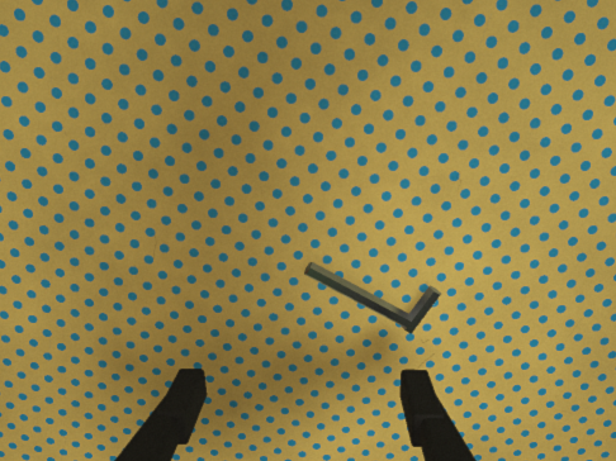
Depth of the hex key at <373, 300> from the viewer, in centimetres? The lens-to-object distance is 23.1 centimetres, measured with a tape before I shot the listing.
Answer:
23.1 centimetres.
